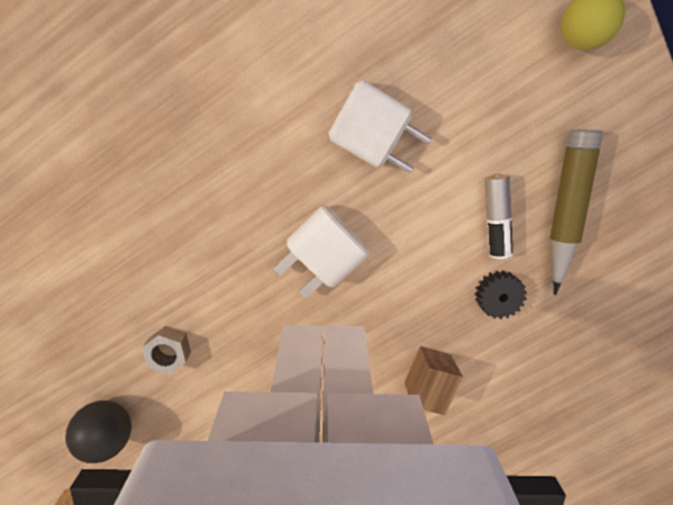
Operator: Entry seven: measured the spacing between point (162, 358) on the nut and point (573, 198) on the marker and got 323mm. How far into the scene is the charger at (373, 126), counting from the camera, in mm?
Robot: 279mm
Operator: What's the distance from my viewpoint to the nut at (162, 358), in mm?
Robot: 344mm
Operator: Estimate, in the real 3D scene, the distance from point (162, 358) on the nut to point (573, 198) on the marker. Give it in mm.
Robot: 323mm
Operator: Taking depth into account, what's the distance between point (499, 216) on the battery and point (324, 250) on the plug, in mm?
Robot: 124mm
